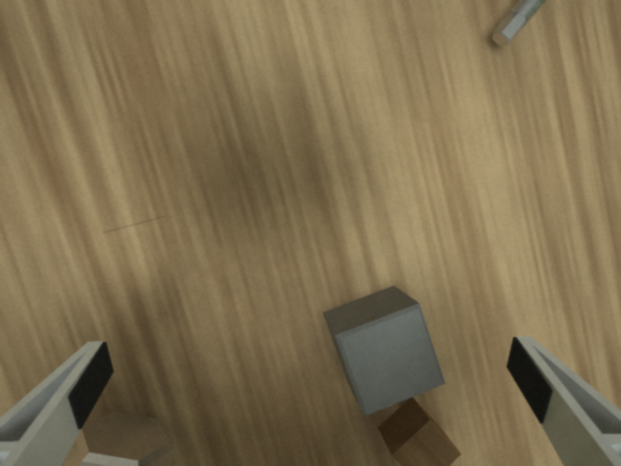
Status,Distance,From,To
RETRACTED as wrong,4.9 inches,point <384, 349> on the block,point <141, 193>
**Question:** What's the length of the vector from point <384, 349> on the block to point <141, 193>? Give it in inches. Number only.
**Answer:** 4.2

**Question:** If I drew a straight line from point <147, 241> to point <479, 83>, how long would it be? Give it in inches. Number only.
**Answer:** 5.7

